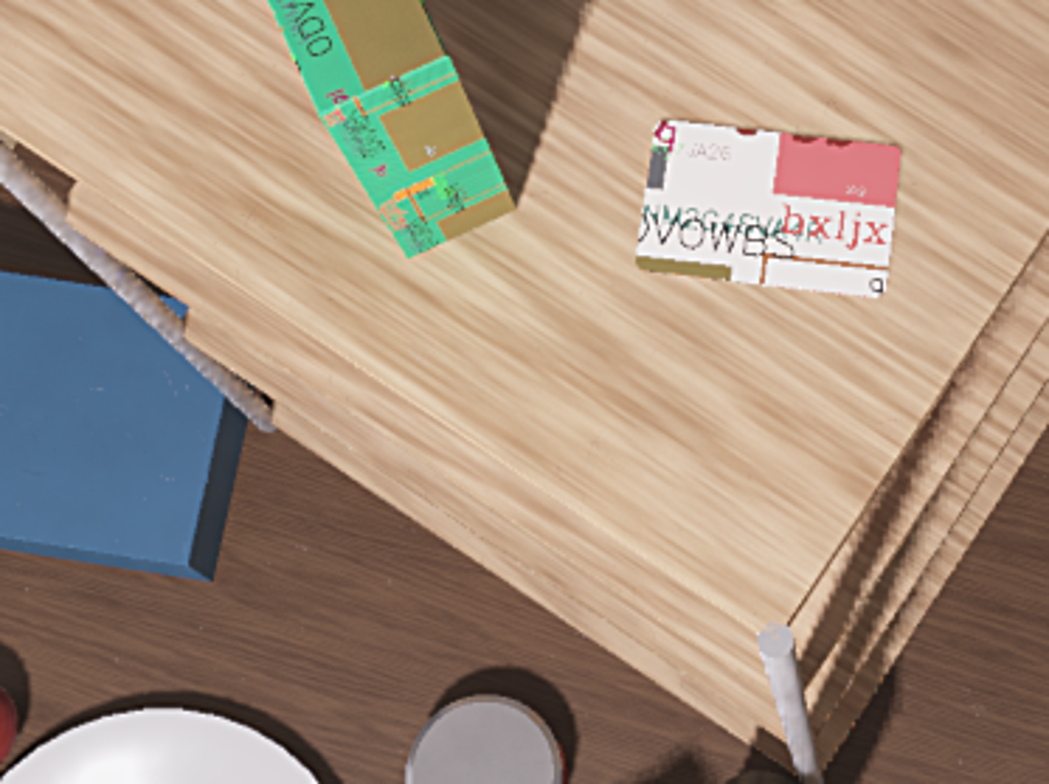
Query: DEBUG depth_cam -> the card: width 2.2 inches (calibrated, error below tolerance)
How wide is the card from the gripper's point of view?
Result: 2.2 inches
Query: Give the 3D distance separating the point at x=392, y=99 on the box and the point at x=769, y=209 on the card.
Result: Roughly 8.1 inches
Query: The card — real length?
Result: Roughly 3.6 inches
